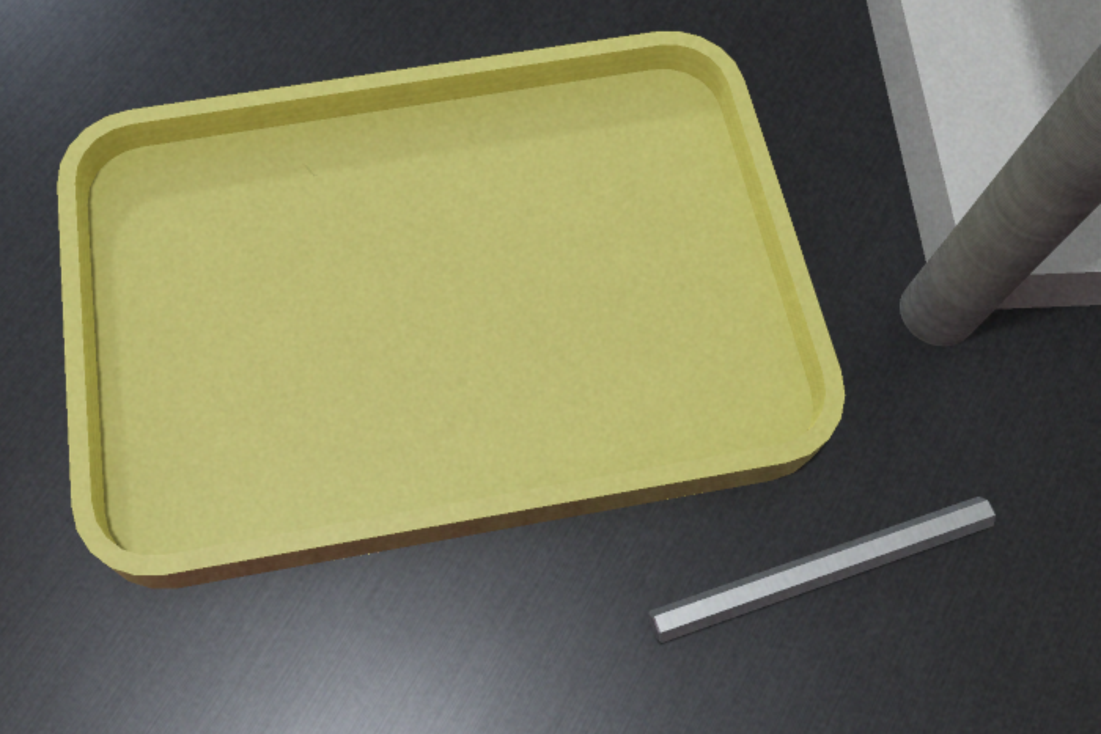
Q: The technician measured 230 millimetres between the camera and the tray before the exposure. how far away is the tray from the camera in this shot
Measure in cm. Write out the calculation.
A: Distance from the camera = 23.0 cm (given)
No estimate is needed, so the answer is 23.0 cm.
